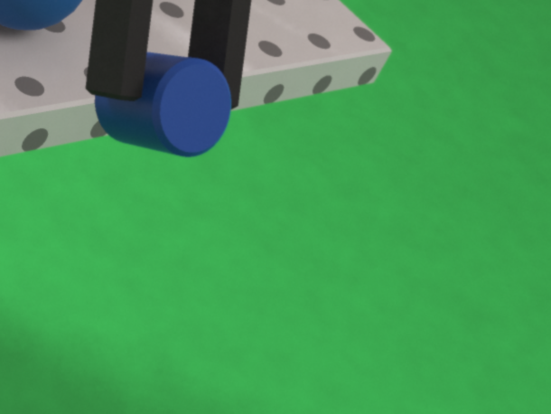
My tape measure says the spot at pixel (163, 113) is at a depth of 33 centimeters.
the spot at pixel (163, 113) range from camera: 33 centimeters
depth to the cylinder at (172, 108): 33.1 centimeters
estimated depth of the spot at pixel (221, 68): 34.9 centimeters
